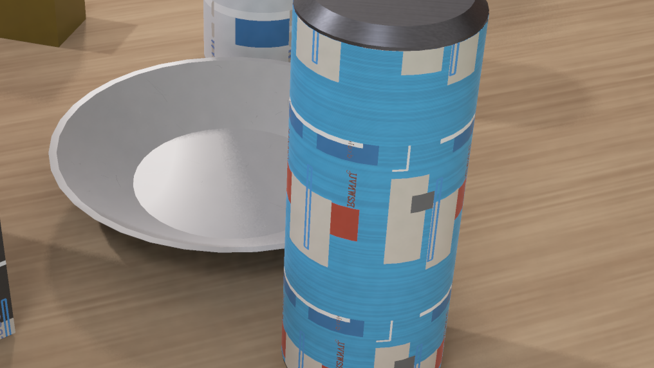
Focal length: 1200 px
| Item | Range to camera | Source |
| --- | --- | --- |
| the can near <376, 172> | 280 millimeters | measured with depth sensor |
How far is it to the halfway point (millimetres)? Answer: 140
